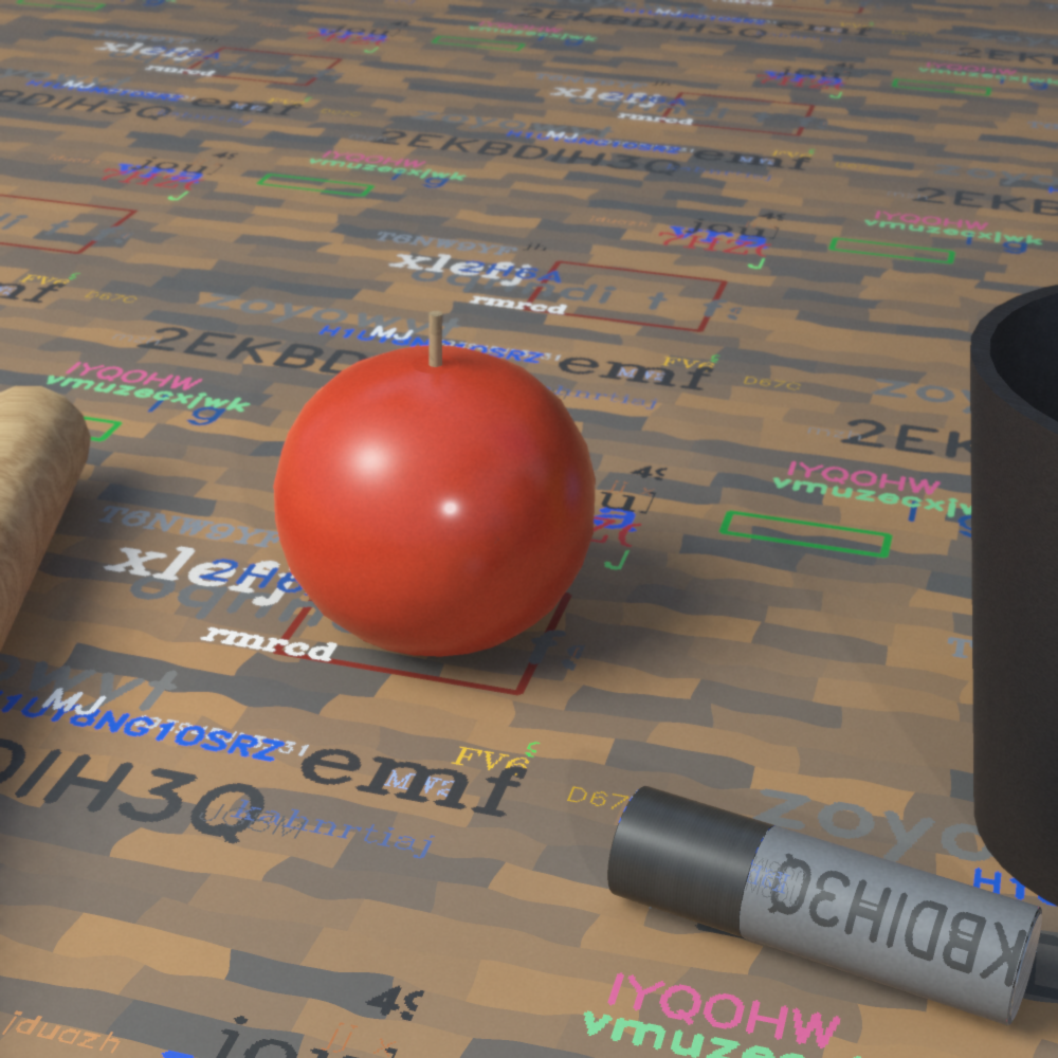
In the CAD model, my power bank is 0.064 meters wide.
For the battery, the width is 0.018 meters.
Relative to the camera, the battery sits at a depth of 0.292 meters.
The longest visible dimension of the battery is 0.066 meters.
